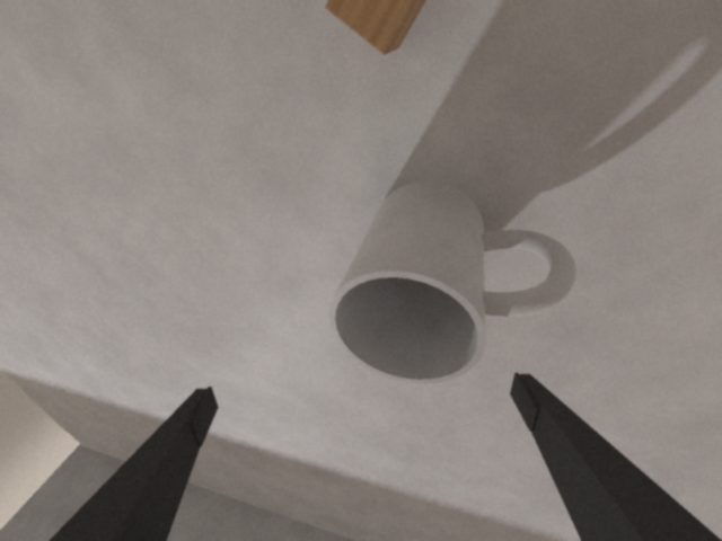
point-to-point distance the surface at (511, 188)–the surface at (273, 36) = 0.144 m.
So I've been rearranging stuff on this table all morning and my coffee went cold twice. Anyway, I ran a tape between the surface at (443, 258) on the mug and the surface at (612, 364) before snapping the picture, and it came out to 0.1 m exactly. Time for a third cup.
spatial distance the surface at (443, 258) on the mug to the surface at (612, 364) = 0.1 m.
